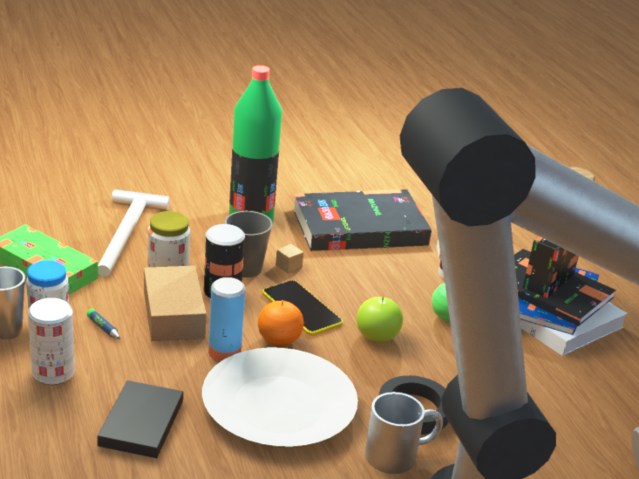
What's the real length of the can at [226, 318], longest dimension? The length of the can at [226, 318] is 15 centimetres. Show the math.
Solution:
Real span ≈ 15.0 cm (given)
No estimate is needed, so the answer is 15.0 cm.
